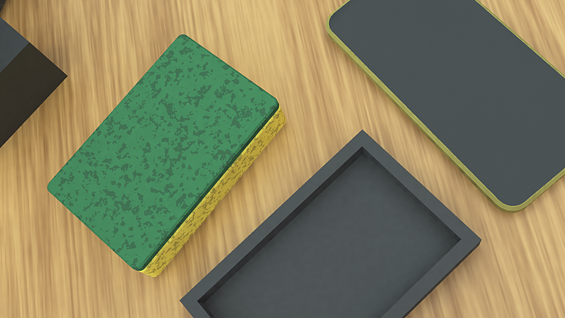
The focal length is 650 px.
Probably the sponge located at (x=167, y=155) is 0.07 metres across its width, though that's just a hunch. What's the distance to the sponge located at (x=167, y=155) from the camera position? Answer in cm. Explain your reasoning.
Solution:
Actual span ≈ 7.6 cm
Endpoints: (116, 106), (221, 199)
Apparent span = √((221 - 116)² + (199 - 106)²) = 140 px
Depth = focal length · actual span / apparent span = 650 · 7.6 / 140 = 35.3 cm
